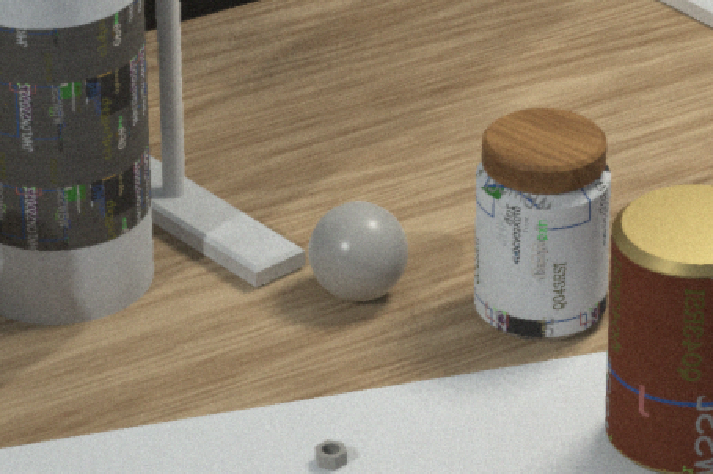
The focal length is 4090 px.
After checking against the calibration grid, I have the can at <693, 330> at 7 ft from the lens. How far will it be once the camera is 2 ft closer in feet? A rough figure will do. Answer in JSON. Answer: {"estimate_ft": 5}
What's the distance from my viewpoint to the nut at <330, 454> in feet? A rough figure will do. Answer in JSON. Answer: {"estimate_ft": 7}
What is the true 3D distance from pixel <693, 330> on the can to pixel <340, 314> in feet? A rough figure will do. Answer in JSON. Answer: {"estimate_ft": 1}
